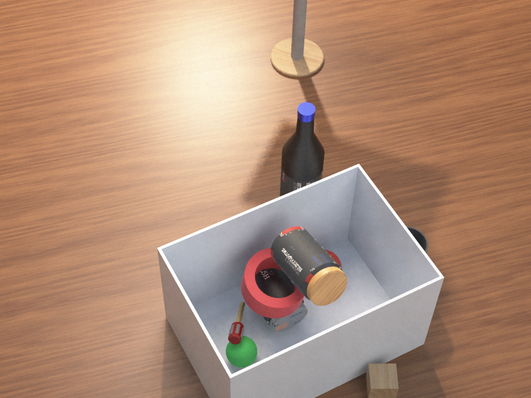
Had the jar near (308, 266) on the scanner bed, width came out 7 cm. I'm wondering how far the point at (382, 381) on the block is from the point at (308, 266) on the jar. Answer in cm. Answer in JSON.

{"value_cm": 24}

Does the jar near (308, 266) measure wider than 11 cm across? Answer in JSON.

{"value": false}

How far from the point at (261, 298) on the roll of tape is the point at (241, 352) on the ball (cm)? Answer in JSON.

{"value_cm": 10}

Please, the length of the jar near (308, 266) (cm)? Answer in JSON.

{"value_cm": 14}

